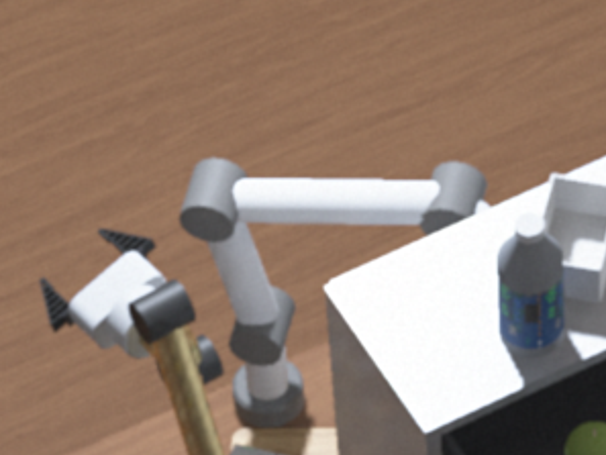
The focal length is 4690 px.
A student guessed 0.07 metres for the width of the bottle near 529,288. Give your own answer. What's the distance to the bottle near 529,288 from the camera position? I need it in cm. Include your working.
Real size ~ 6.6 cm
Endpoints: (496, 286), (561, 283)
Apparent size = sqrt((561 - 496)**2 + (286 - 283)**2) = 65 px
Depth = focal length * real size / apparent size = 4690 * 6.6 / 65 = 476.2 cm
